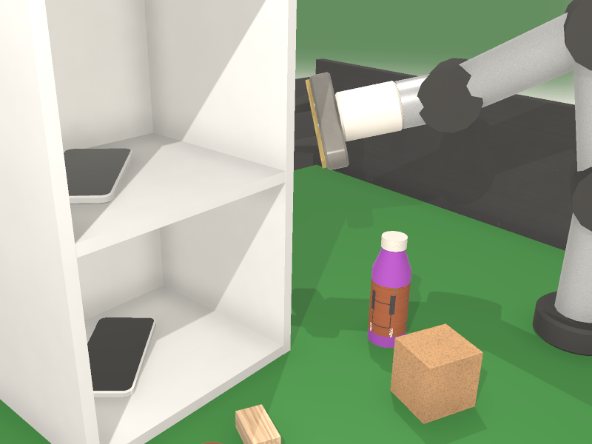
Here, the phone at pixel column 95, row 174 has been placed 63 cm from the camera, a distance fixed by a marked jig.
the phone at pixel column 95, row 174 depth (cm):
63
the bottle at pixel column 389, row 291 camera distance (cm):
75
